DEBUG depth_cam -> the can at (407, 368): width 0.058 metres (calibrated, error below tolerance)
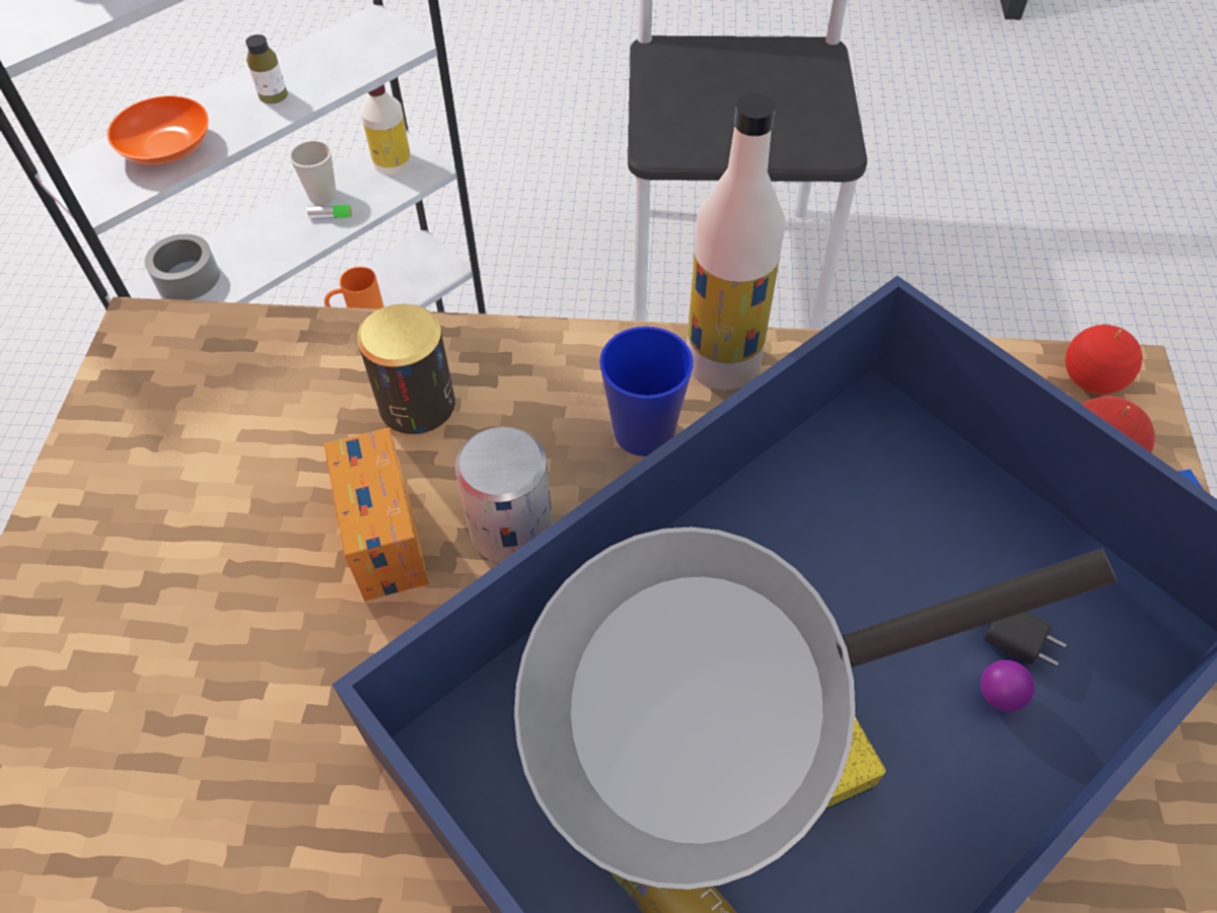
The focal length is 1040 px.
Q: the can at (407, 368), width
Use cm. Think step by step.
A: Actual size = 5.8 cm (given)
So the width is 5.8 cm.
